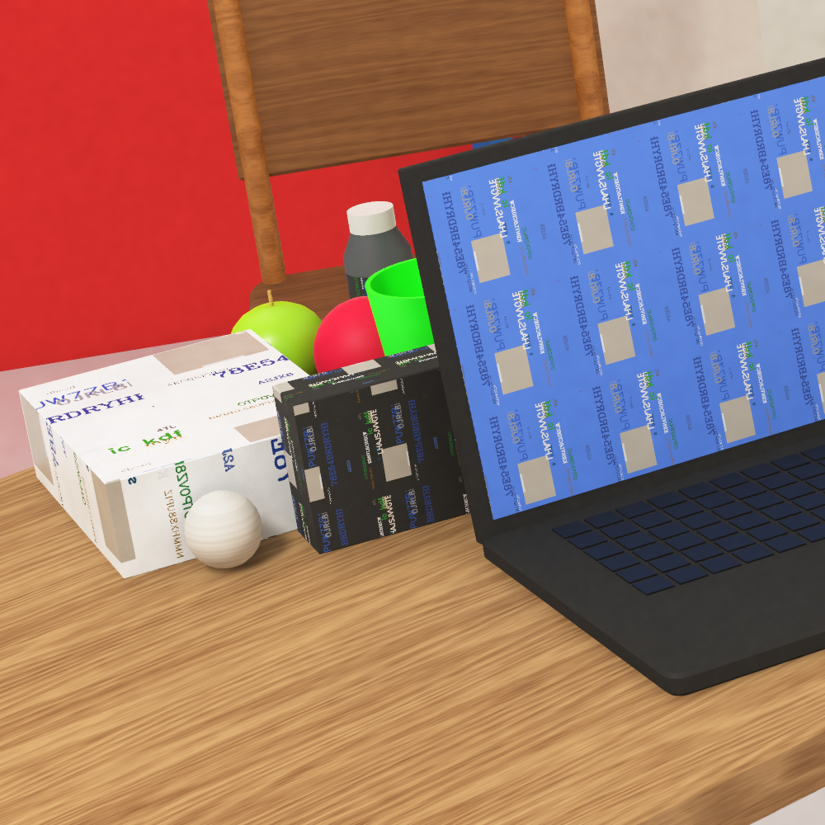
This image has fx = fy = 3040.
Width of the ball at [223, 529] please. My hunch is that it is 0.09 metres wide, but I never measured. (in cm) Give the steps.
Distance from the camera ≈ 165.1 cm
Endpoints: (184, 529), (261, 529)
Size in the image = 261 - 184 = 77 px
True size = distance from the camera * size in the image / focal length = 165.1 * 77 / 3040 = 4.2 cm
